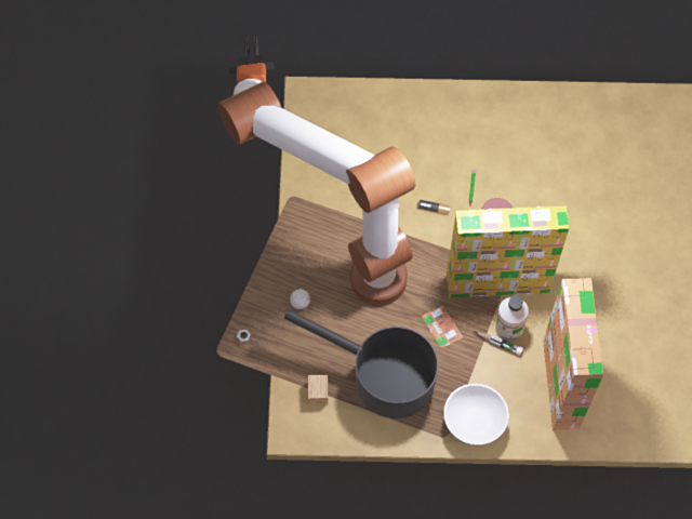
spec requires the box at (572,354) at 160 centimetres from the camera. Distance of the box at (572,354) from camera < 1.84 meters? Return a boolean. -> false
